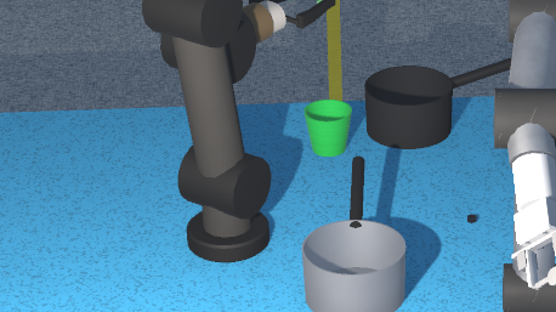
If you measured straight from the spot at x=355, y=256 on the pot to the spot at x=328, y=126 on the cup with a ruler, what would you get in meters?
0.39 m

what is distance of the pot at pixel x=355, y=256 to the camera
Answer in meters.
2.96 m

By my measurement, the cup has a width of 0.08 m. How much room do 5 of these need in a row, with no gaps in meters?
0.4 m

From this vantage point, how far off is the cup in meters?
3.37 m

